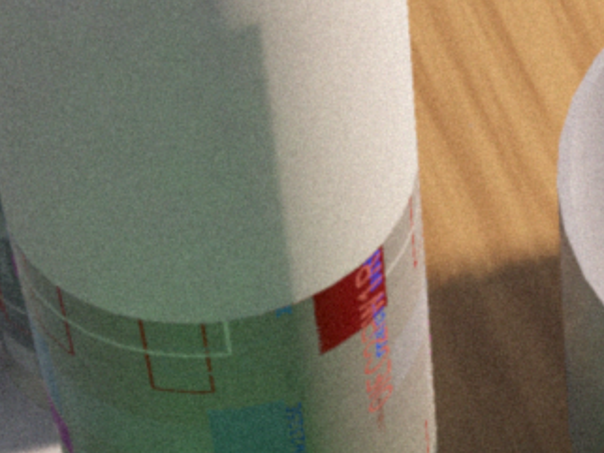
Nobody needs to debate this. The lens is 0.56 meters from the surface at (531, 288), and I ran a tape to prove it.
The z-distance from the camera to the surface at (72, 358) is 0.423 meters.
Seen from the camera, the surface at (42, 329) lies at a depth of 0.428 meters.
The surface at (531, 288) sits 0.56 meters from the camera.
